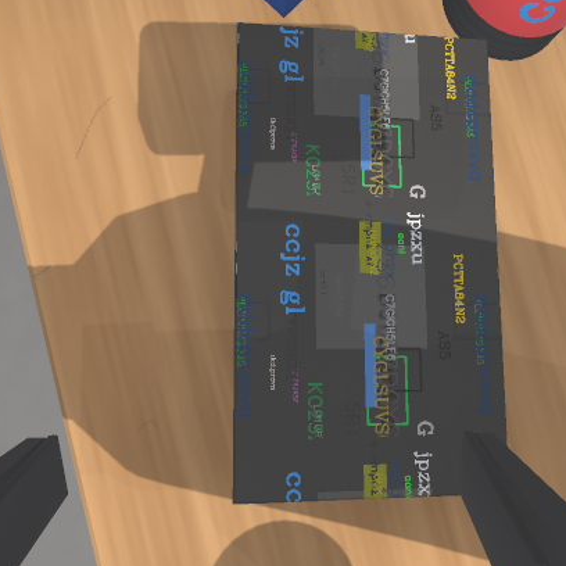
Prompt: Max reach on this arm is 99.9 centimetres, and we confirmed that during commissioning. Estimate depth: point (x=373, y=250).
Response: 15.8 centimetres

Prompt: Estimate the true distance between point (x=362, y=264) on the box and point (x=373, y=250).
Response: 0.6 centimetres

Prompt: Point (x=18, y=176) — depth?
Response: 18.3 centimetres

